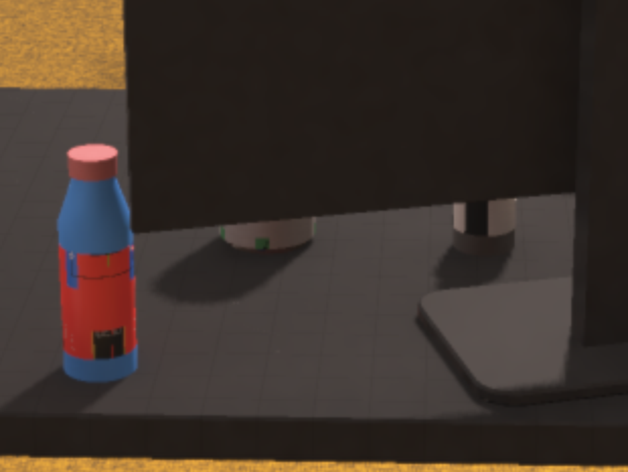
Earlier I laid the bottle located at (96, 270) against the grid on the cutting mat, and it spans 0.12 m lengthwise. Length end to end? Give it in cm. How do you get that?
Actual size ≈ 12.0 cm, as given
Answer: 12.0 cm
